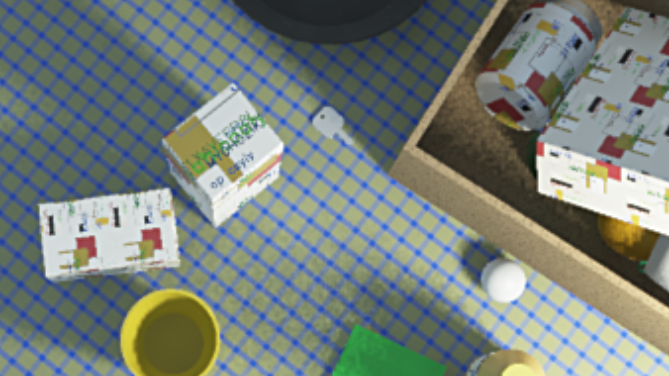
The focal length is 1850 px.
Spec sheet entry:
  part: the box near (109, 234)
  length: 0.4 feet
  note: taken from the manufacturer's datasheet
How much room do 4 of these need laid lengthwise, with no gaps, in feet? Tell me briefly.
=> That comes to 1.6 feet.
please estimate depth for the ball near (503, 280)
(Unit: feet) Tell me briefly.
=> 5.7 feet.
